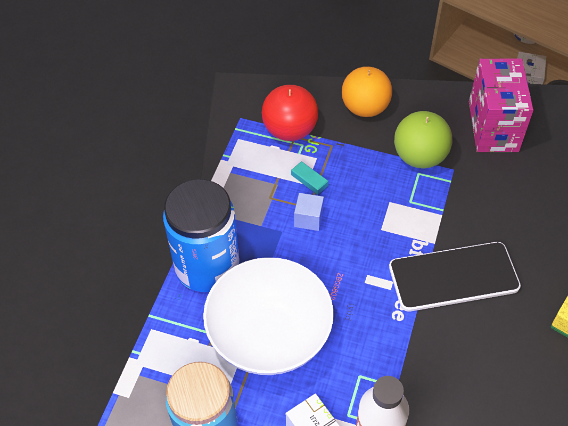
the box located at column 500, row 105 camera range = 114.5 centimeters
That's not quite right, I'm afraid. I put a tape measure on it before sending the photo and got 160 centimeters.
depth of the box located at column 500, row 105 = 160 centimeters
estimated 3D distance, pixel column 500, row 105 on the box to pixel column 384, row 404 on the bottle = 69.4 centimeters
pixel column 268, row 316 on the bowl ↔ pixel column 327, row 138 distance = 42.5 centimeters
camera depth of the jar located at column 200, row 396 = 124.7 centimeters
